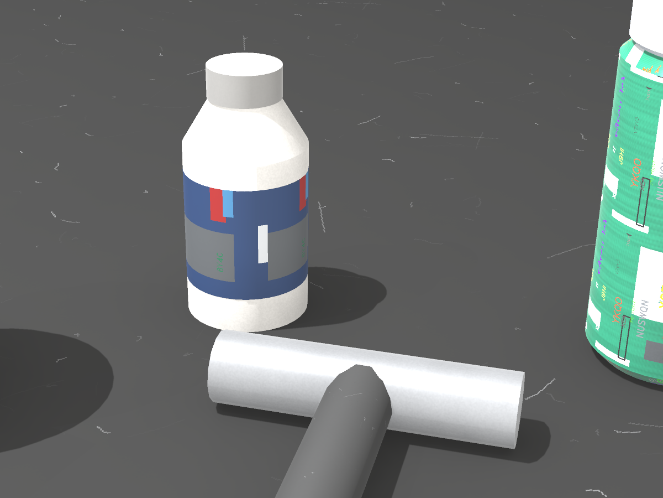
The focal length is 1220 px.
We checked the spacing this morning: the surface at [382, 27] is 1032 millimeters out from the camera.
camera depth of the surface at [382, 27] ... 1032 millimeters.
